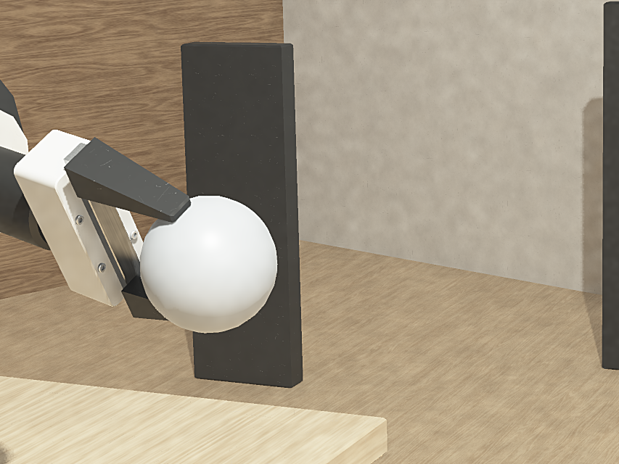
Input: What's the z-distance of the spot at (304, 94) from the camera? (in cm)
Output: 509.6 centimeters
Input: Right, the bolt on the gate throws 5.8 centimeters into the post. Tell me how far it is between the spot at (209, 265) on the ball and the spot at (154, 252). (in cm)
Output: 2.9 centimeters
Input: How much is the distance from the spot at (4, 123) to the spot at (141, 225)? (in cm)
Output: 388.4 centimeters
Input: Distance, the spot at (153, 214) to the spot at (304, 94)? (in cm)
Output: 426.7 centimeters
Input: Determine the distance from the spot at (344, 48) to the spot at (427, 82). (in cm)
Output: 32 centimeters
